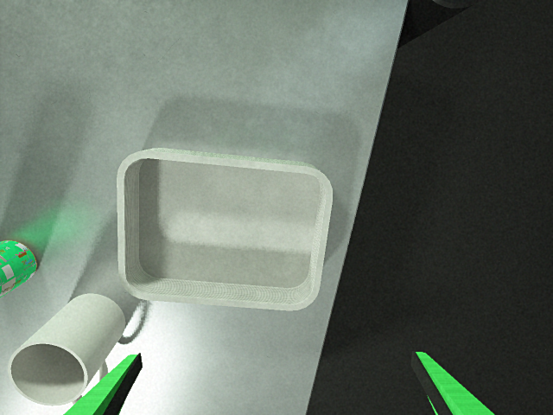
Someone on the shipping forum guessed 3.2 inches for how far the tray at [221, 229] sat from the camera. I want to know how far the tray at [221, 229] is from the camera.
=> About 14.9 inches.
